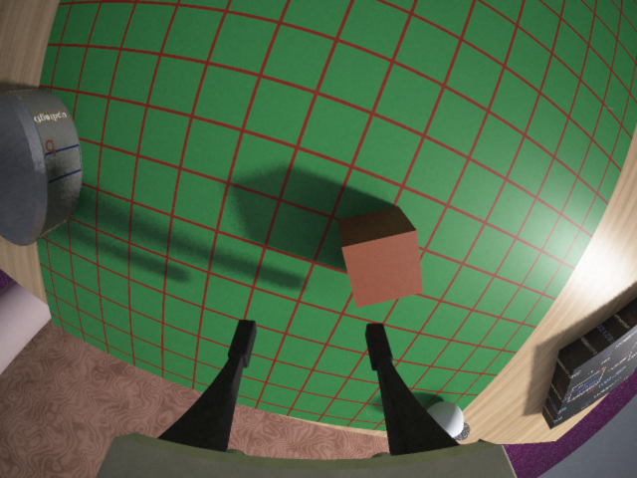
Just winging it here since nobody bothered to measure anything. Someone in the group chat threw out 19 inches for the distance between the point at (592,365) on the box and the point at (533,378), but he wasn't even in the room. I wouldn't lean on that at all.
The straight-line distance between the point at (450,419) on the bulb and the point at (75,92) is 12.1 inches.
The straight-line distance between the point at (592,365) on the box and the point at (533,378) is 2.2 inches.
